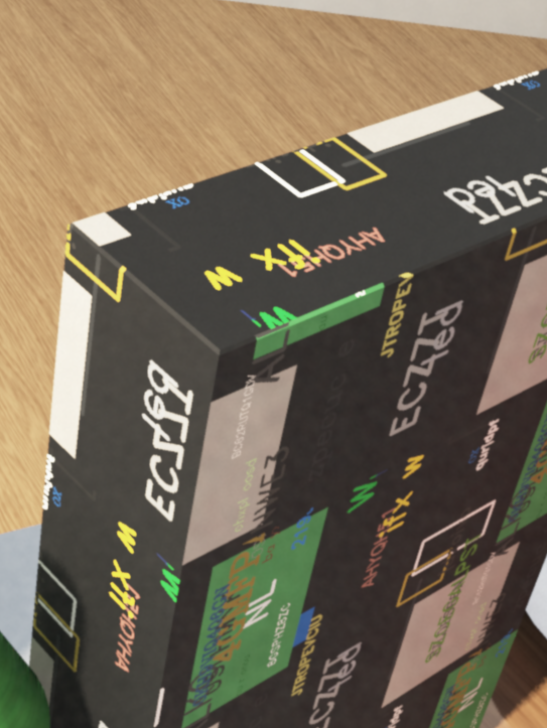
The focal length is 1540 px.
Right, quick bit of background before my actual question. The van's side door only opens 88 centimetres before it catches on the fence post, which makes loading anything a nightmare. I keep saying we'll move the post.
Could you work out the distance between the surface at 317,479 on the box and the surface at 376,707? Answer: ~15.3 centimetres.
